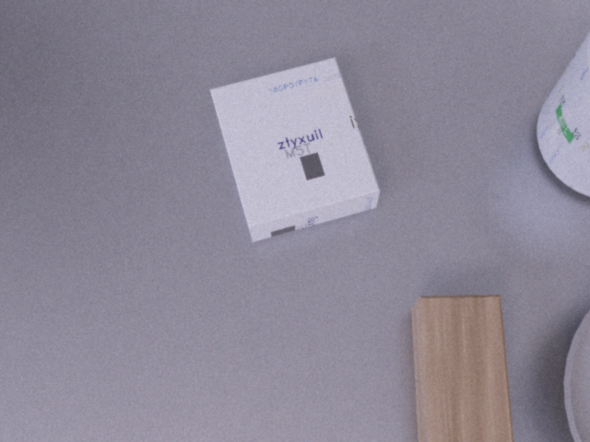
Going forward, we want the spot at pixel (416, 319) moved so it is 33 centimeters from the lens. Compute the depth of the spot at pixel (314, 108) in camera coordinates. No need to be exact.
approximately 41 centimeters

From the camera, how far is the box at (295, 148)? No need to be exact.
approximately 41 centimeters

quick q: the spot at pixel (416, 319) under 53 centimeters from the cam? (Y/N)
Y

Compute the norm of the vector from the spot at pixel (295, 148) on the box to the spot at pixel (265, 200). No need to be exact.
approximately 3 centimeters

